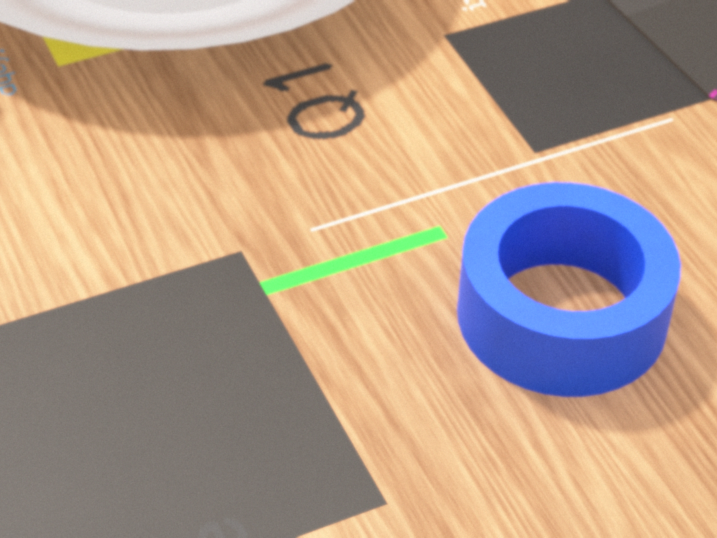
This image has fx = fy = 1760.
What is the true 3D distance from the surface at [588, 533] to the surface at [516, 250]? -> The distance is about 73 millimeters.
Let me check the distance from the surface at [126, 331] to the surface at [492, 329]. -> Close to 81 millimeters.
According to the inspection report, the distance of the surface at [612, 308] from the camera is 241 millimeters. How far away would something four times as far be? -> That would be 964 millimeters.
